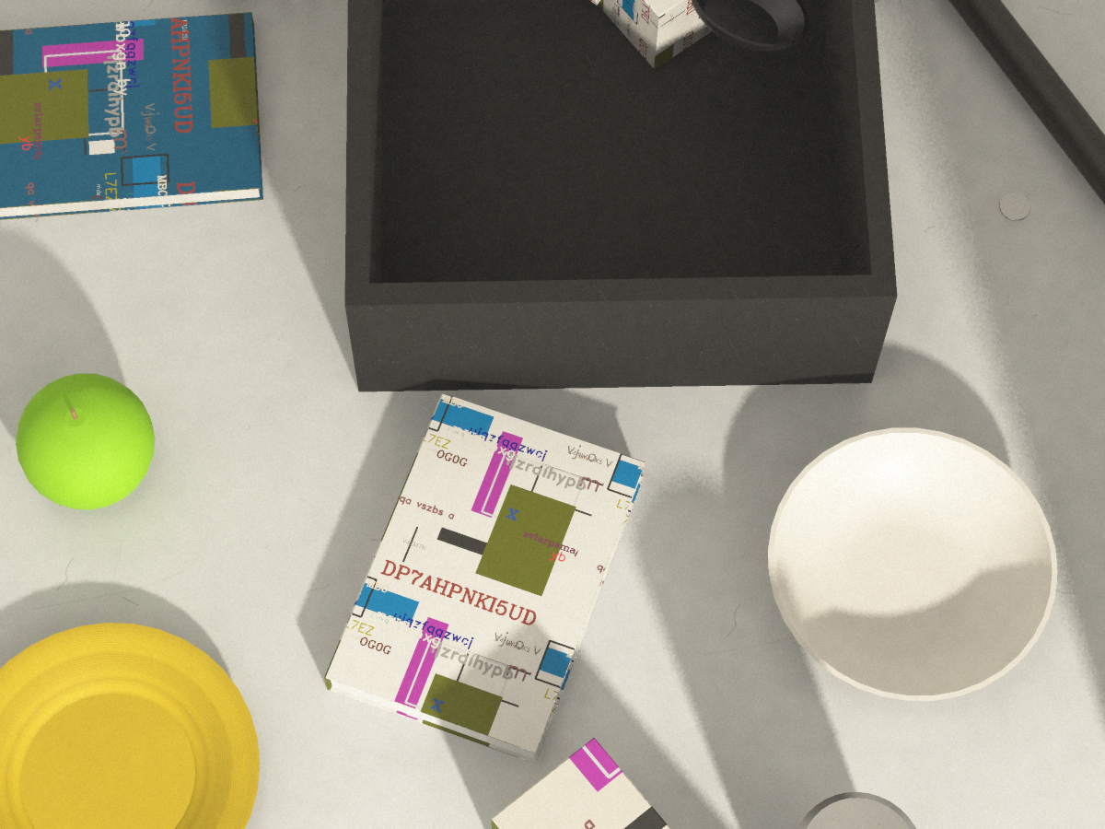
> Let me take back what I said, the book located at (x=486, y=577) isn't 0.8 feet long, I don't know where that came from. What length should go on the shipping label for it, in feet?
The longest visible dimension of the book located at (x=486, y=577) is 0.6 feet.
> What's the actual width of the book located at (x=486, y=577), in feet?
The span of the book located at (x=486, y=577) from edge to edge is 0.4 feet.
